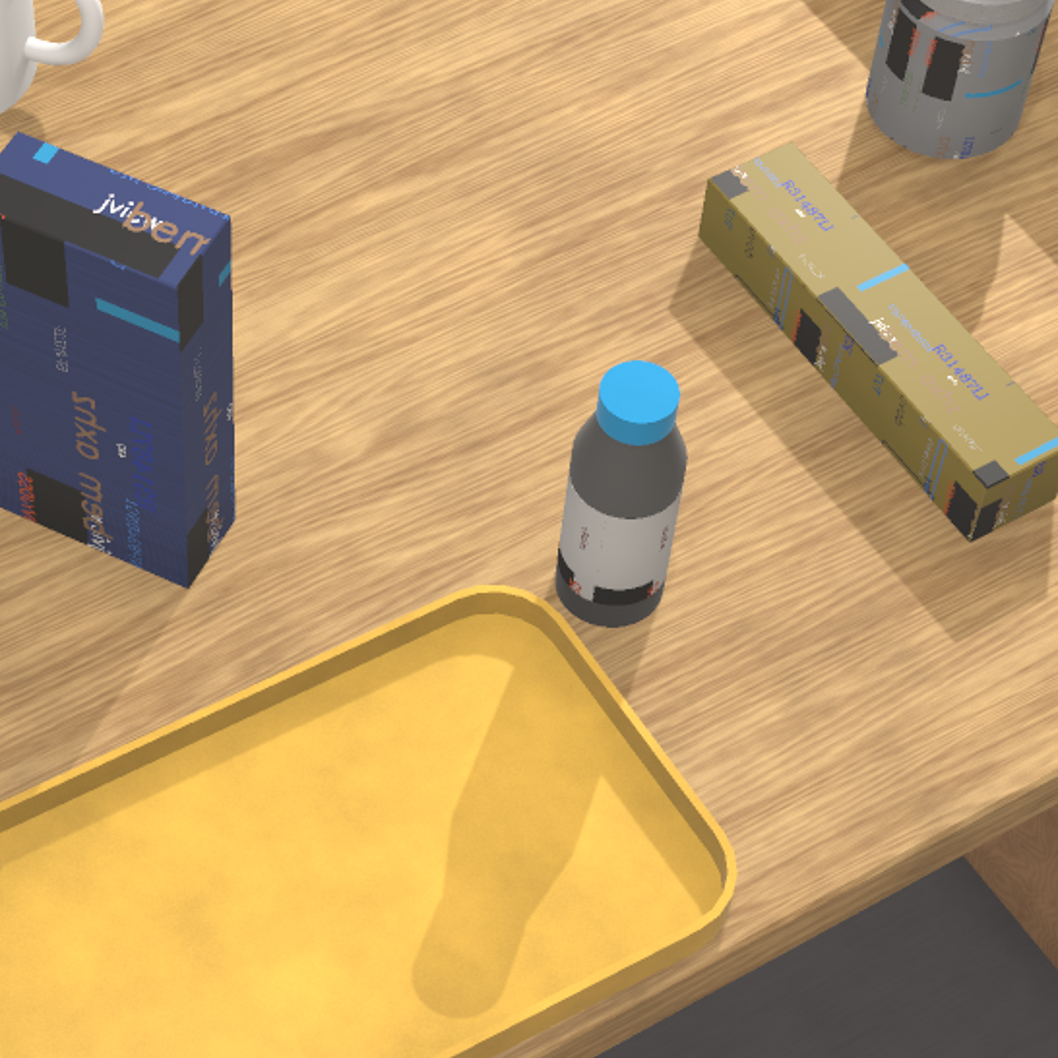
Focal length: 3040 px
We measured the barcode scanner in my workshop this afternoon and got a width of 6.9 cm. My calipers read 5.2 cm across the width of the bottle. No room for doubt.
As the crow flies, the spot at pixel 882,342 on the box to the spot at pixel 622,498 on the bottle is 21.1 cm.
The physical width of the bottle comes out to 5.2 cm.
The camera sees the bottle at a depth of 139.7 cm.
